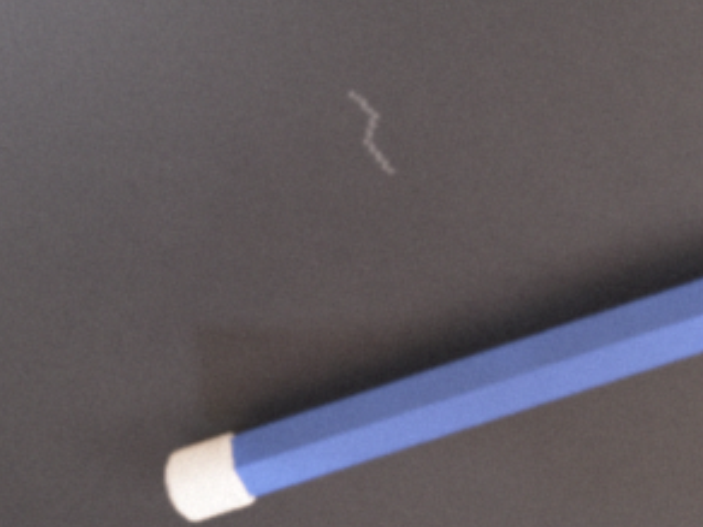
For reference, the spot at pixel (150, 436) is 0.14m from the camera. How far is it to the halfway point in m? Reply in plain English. That comes to 0.07m.
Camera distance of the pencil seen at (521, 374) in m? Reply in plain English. The camera sees the pencil seen at (521, 374) at a depth of 0.122m.
